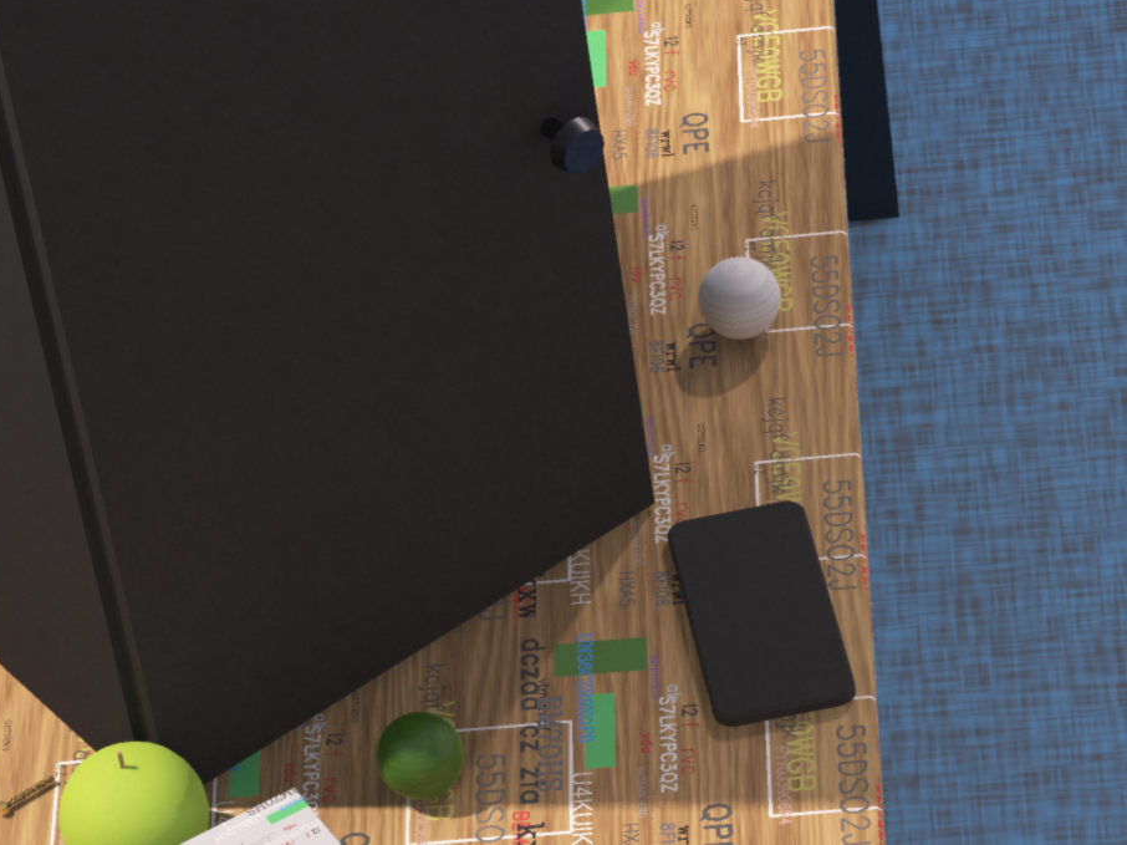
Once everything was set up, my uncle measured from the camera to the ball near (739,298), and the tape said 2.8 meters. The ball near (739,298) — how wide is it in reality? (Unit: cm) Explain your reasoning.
Depth = 280.0 cm (given)
Edges: (699, 298), (779, 298)
Apparent size = 779 - 699 = 80 px
Focal length ≈ 5860 px
Real size = depth * apparent size / focal length = 280.0 * 80 / 5860 = 3.8 cm
